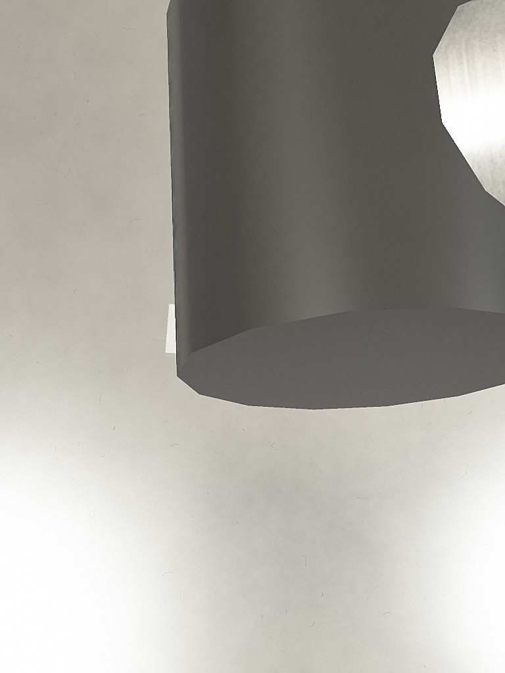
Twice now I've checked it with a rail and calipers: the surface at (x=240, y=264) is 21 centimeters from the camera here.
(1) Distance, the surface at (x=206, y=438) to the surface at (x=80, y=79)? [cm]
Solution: 29.5
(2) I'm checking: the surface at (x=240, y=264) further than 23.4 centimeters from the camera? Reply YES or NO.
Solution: NO.
